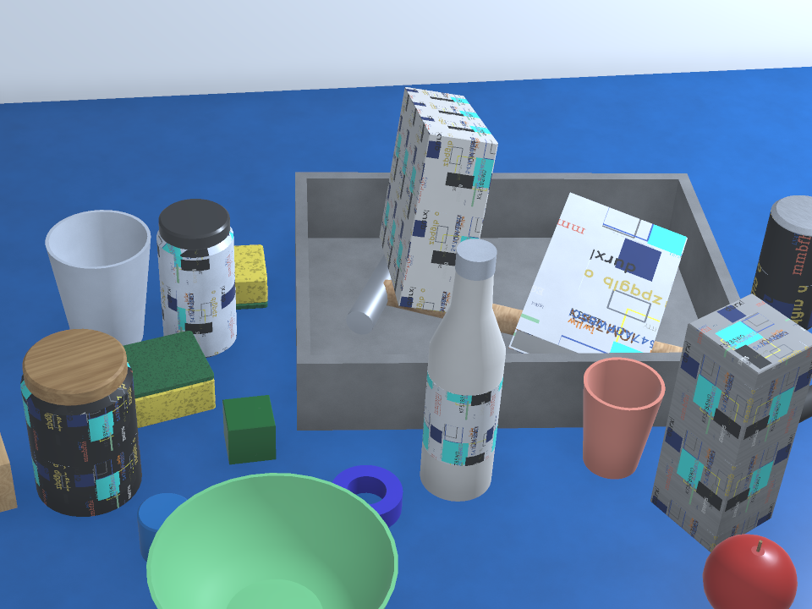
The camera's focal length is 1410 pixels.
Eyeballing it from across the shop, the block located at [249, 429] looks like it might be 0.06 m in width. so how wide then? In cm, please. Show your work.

Depth ≈ 115.9 cm
Edges: (224, 432), (275, 427)
Apparent span = √((275 - 224)² + (432 - 427)²) = 51 px
Physical span = depth × apparent span / focal length = 115.9 × 51 / 1410 = 4.2 cm
